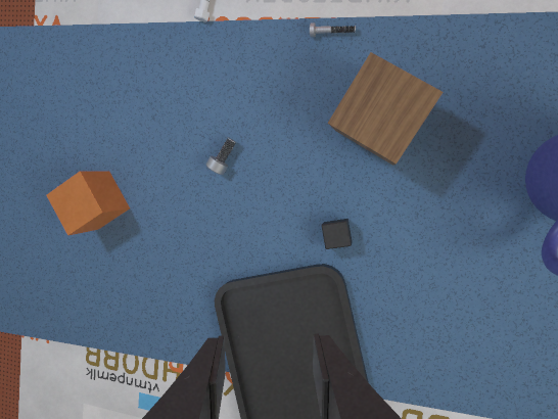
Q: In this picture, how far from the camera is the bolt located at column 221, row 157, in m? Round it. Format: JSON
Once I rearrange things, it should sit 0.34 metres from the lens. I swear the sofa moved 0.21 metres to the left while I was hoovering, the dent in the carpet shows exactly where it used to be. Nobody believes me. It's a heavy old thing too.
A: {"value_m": 0.38}
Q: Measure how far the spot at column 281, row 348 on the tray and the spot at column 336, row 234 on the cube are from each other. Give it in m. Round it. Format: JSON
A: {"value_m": 0.13}
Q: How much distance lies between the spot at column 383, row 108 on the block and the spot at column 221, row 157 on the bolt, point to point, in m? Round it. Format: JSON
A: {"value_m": 0.15}
